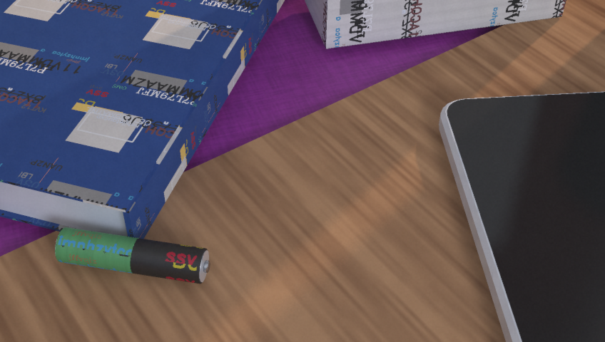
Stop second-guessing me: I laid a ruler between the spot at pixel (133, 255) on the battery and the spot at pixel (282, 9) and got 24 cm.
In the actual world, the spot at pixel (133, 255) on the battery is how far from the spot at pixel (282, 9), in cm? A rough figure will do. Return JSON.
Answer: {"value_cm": 24}
